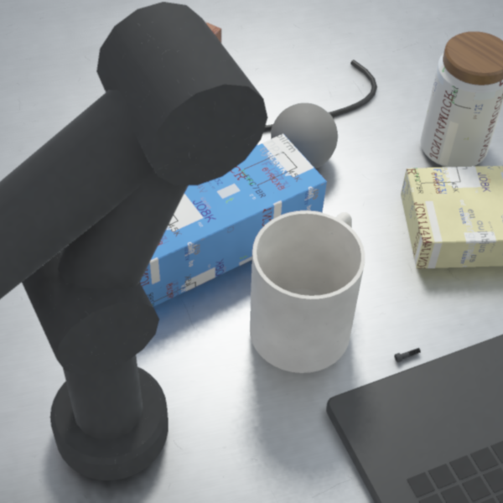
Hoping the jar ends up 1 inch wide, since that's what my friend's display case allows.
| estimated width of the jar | 3 inches |
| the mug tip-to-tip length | 5 inches |
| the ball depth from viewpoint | 35 inches |
